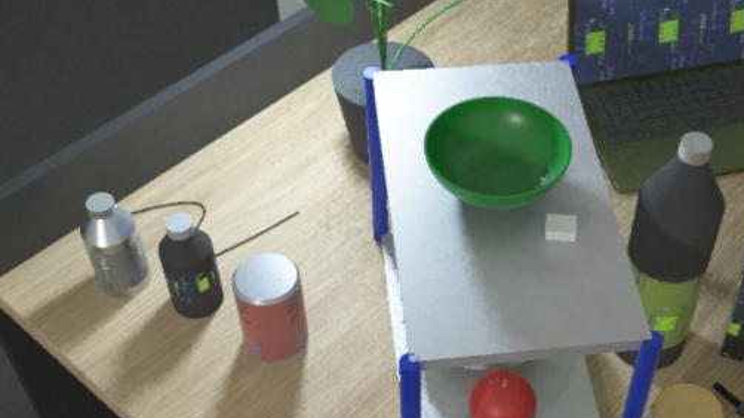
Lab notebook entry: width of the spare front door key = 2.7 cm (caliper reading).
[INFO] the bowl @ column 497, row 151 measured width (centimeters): 14.2
